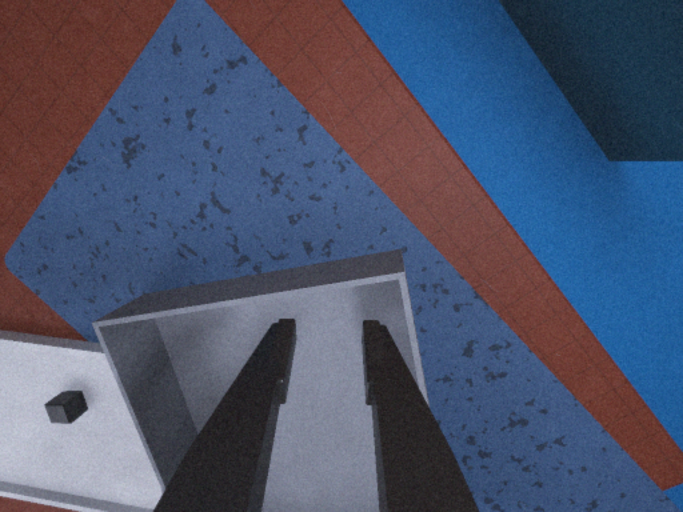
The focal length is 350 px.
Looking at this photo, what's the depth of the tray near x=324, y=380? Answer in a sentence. The distance from the camera to the tray near x=324, y=380 is 242 millimeters.
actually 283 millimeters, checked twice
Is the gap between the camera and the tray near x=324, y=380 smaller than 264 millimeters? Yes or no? no
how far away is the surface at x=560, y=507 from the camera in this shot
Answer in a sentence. The distance between the lens and the surface at x=560, y=507 is 289 millimeters.
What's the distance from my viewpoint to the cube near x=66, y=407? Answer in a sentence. The distance between the lens and the cube near x=66, y=407 is 304 millimeters.
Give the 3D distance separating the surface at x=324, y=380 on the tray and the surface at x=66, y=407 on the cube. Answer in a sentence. The surface at x=324, y=380 on the tray and the surface at x=66, y=407 on the cube are 231 millimeters apart.
